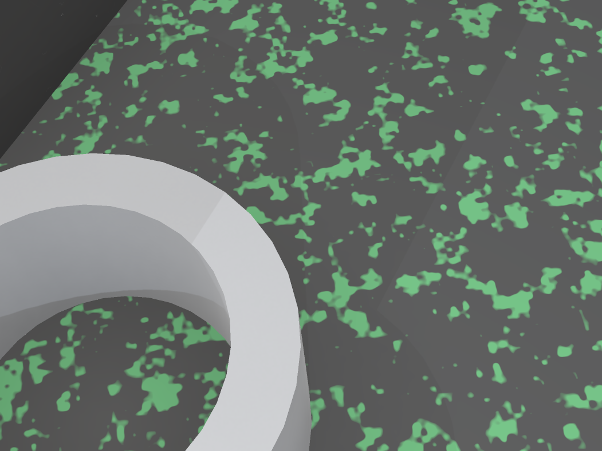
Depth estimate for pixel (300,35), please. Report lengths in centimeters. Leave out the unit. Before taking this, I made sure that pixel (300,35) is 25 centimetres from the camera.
25

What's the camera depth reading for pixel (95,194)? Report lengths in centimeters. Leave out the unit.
18.2

